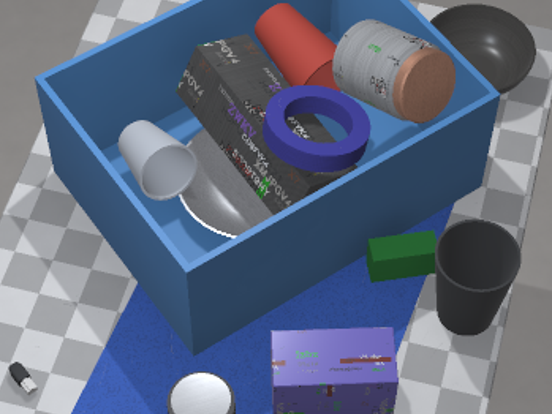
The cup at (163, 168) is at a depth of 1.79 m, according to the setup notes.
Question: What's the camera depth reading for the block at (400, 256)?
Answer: The range from the camera to the block at (400, 256) is 1.7 m.

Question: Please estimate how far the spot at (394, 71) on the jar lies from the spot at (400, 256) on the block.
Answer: The distance from the spot at (394, 71) on the jar to the spot at (400, 256) on the block is 0.22 m.

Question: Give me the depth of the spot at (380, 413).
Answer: The camera is separated from the spot at (380, 413) by 1.63 m.

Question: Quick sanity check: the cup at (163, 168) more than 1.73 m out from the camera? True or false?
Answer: True.

